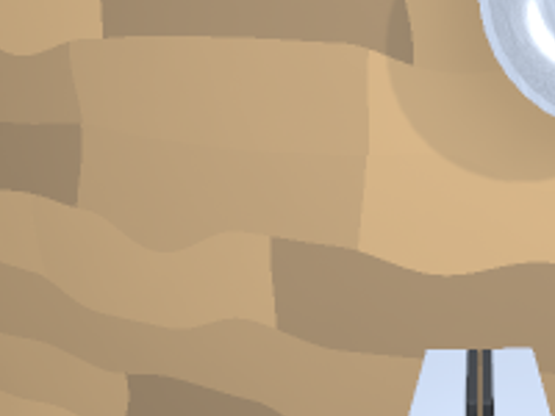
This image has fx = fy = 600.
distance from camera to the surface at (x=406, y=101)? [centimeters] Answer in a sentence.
The scene depth at the surface at (x=406, y=101) is 20.7 cm.
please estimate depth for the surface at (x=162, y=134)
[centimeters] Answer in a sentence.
The surface at (x=162, y=134) has a depth from the camera of 24.7 cm.
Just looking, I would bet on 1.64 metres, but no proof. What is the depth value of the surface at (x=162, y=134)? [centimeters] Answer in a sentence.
The range from the camera to the surface at (x=162, y=134) is 24.7 cm.
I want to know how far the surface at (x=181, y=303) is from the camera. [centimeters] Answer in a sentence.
Seen from the camera, the surface at (x=181, y=303) lies at a depth of 26.5 cm.
